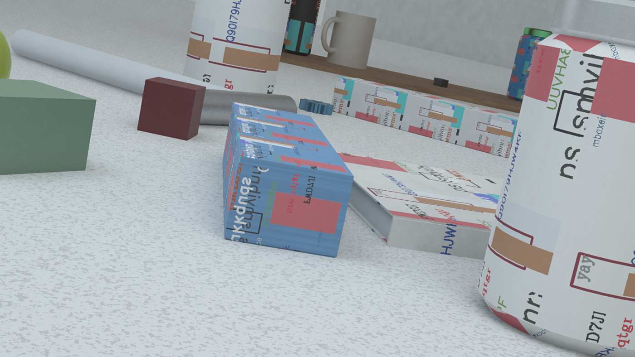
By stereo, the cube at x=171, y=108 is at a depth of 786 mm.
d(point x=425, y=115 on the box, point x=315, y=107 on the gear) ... 142 mm
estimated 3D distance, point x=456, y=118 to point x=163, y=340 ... 864 mm
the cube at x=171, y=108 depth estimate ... 786 mm
